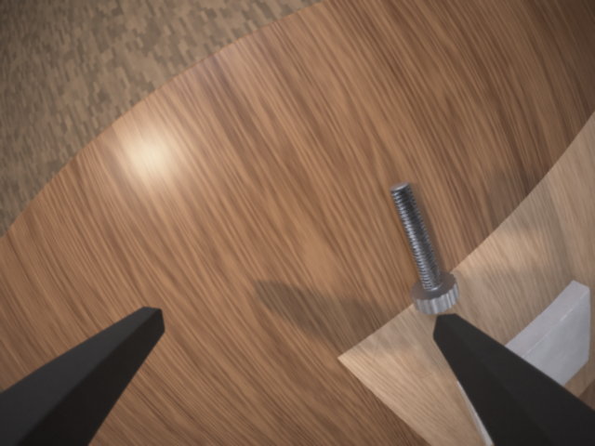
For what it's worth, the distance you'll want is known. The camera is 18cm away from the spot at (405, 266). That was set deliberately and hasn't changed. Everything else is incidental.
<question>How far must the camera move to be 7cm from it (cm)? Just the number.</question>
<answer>11</answer>
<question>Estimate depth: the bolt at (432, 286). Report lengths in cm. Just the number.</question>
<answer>16.1</answer>
